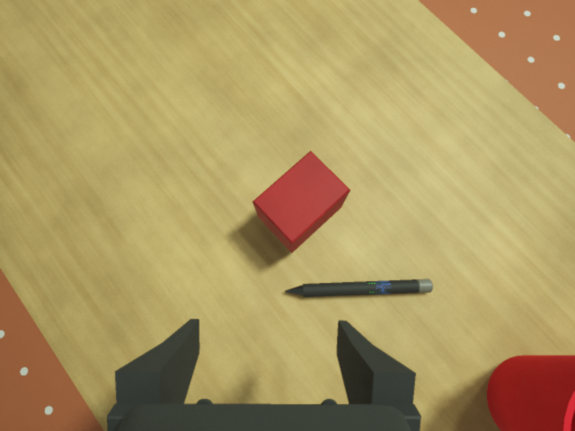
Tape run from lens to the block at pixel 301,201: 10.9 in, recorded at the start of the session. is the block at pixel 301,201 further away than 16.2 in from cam No.
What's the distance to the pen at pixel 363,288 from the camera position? 12.1 in.
